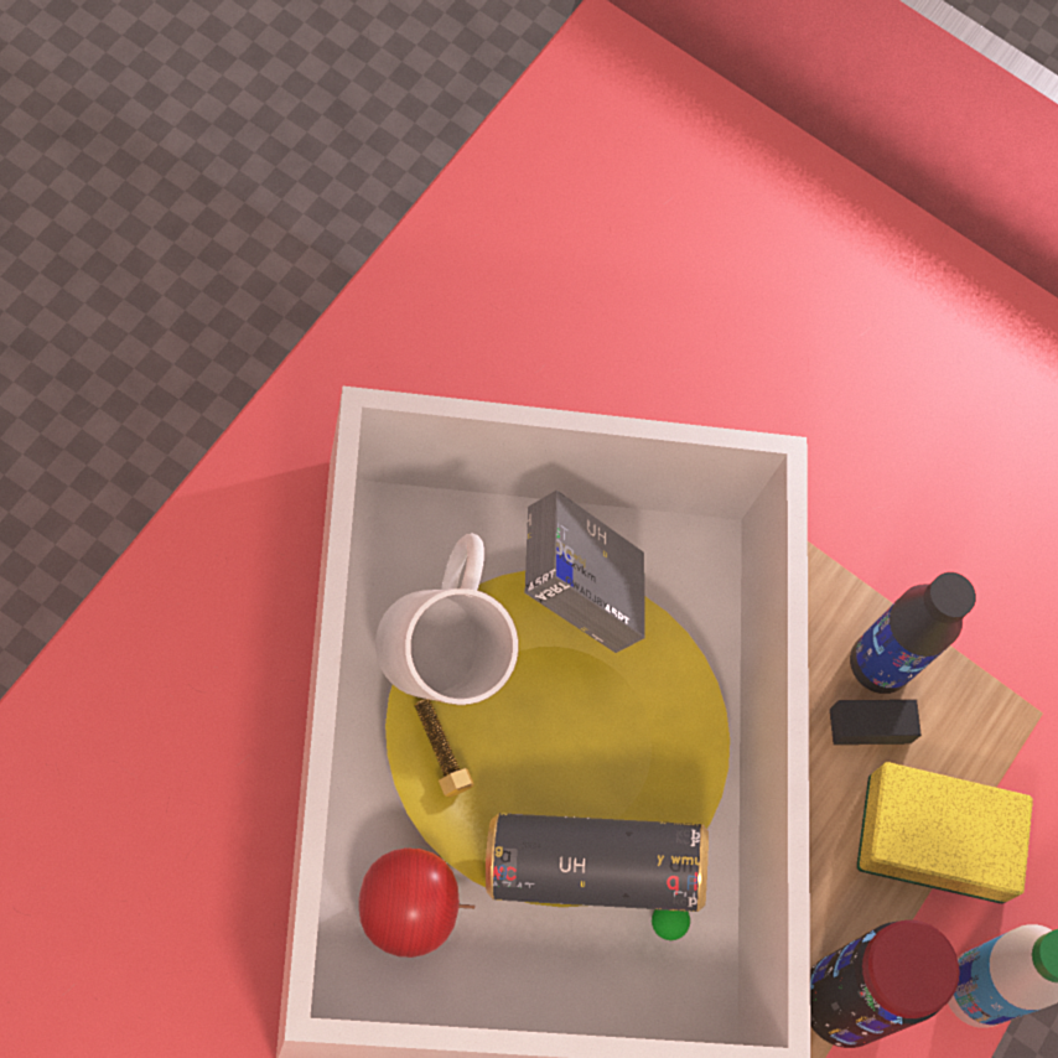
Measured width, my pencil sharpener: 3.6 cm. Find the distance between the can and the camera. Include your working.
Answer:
Physical size ≈ 5.1 cm
Endpoints: (594, 904), (599, 819)
Apparent size = √((599 - 594)² + (904 - 819)²) = 85 px
Focal length ≈ 2020 px
Depth = focal length × physical size / apparent size = 2020 × 5.1 / 85 = 121.2 cm
